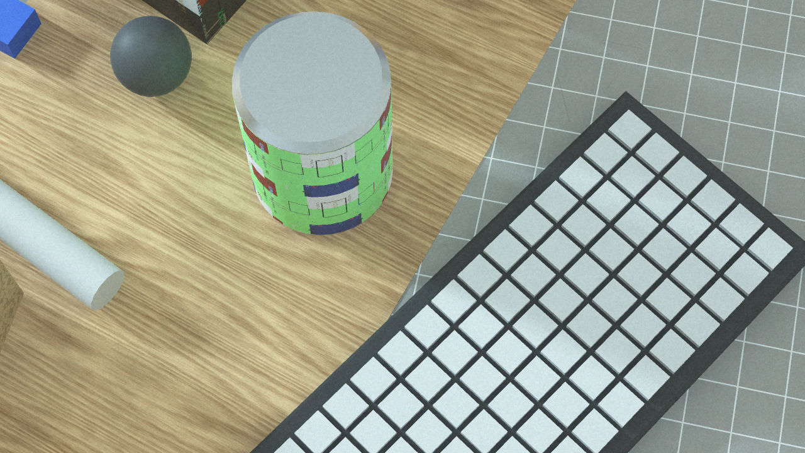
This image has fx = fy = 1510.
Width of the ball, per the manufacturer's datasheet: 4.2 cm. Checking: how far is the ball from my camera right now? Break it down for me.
Physical size = 4.2 cm, as given
Endpoints: (110, 56), (191, 56)
Size in the image = 191 - 110 = 81 px
Distance = focal length * physical size / size in the image = 1510 * 4.2 / 81 = 78.3 cm
